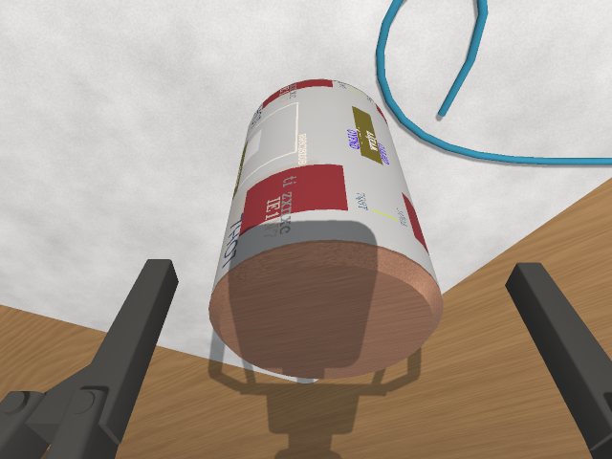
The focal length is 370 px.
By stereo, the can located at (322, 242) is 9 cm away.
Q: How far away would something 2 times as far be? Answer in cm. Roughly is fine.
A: 18 cm.
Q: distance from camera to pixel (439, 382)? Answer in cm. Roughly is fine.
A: 38 cm.
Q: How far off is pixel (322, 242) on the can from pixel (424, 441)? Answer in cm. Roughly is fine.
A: 53 cm.
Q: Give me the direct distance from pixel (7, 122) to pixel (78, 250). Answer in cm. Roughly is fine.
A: 9 cm.
